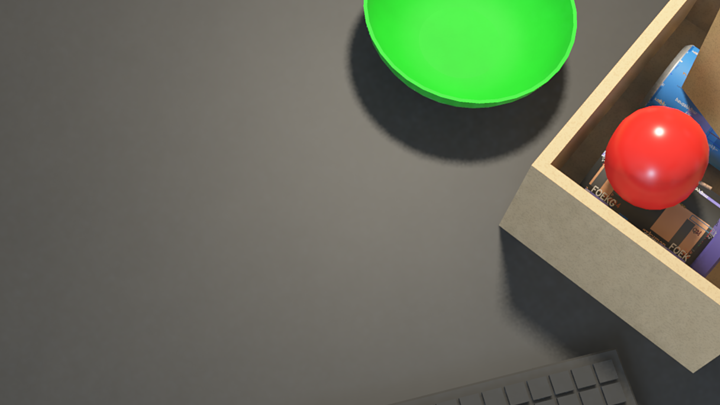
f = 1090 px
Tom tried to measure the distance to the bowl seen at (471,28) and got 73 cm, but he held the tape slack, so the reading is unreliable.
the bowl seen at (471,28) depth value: 101.1 cm
